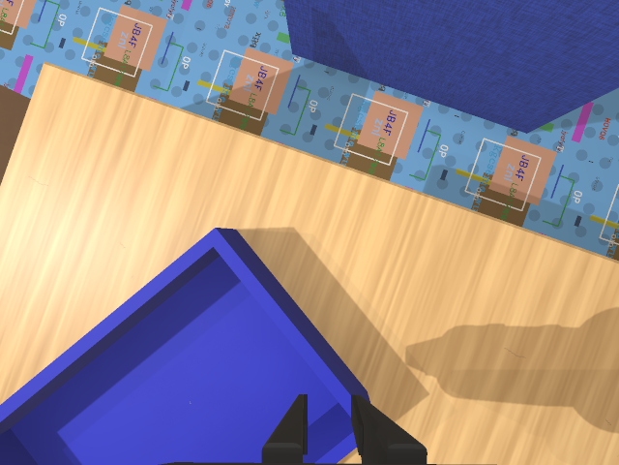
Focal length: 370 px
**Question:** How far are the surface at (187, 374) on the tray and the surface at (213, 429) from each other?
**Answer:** approximately 0.036 m

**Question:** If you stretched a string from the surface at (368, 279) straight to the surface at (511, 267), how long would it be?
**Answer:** approximately 0.085 m

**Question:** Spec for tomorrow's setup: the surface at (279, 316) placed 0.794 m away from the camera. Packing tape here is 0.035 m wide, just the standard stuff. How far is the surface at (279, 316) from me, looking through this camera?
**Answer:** approximately 0.179 m

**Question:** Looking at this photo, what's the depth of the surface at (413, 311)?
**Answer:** approximately 0.22 m

